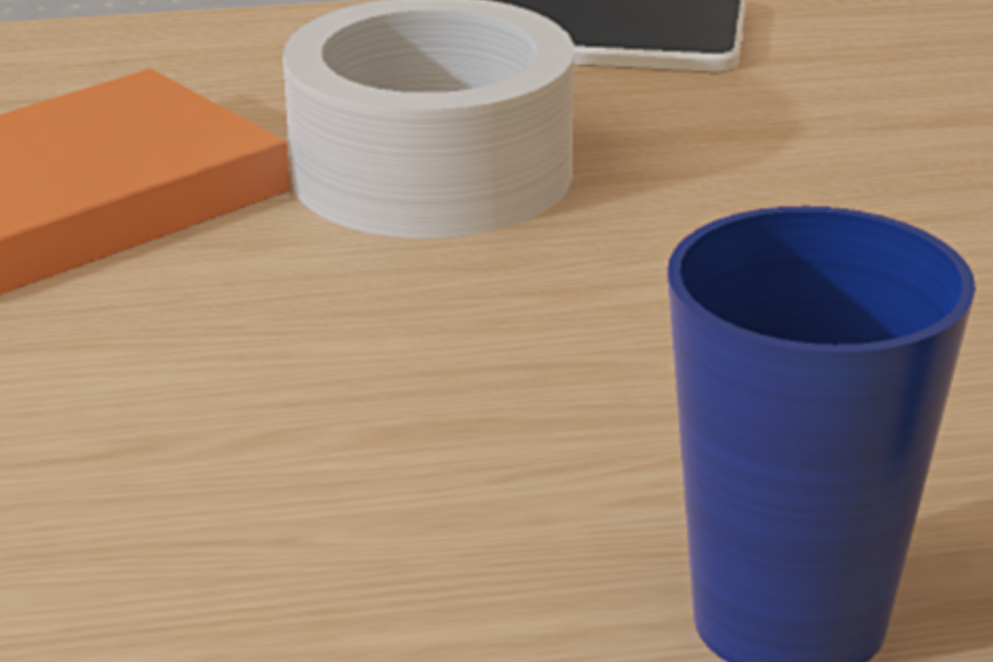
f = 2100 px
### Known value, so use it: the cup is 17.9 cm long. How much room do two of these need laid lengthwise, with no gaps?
35.8 cm

